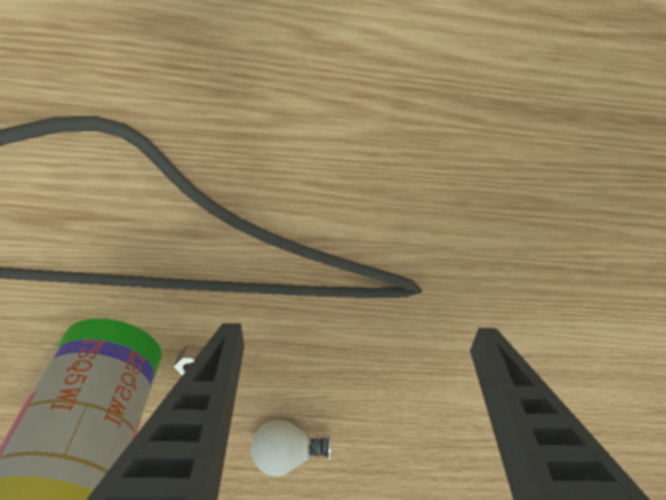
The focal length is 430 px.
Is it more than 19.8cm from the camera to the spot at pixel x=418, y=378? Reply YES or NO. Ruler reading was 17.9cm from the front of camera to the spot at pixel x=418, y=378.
NO
